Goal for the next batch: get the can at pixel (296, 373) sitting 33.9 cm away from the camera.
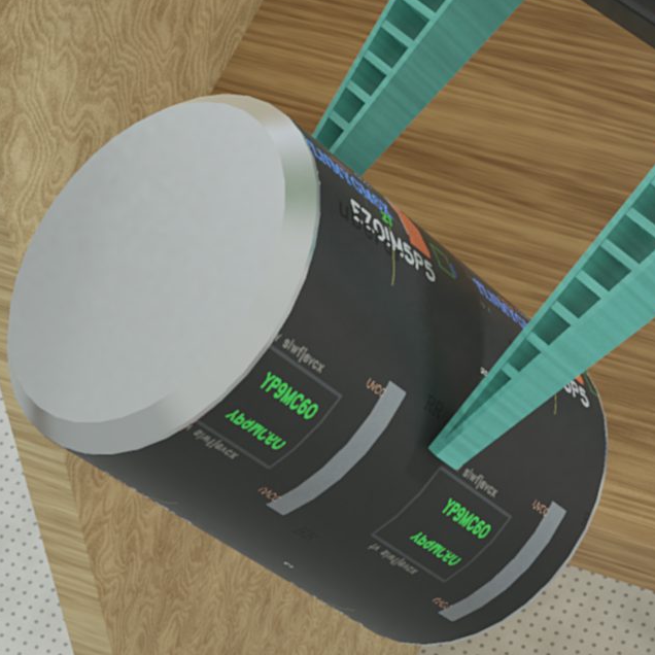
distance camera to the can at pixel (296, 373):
38.4 cm
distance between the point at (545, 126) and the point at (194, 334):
46.3 cm
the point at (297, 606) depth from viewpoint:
122 cm
